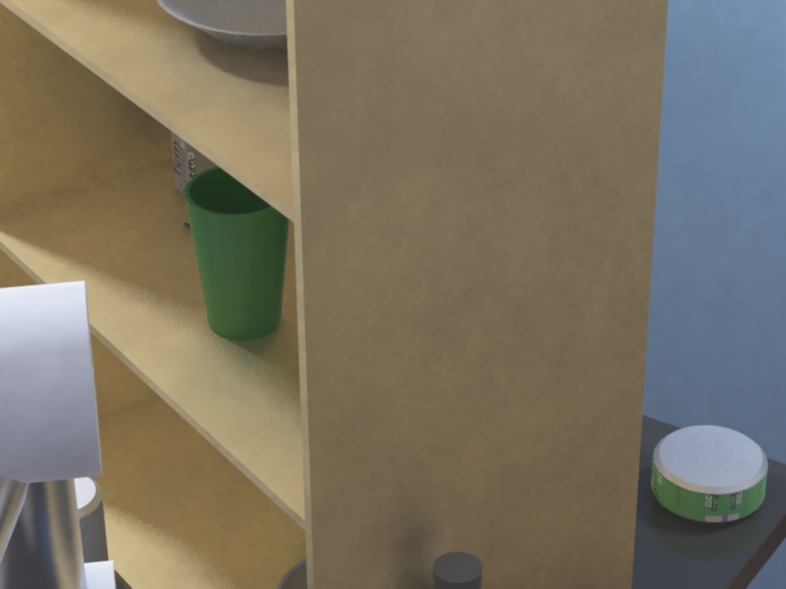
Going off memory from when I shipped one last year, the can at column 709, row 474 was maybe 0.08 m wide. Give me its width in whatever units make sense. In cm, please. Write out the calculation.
Depth ~ 165.5 cm
Edge pixels: (652, 470), (766, 478)
Apparent span = sqrt((766 - 652)**2 + (478 - 470)**2) = 114 px
Focal length ~ 2220 px
Actual span = depth * apparent span / focal length = 165.5 * 114 / 2220 = 8.5 cm
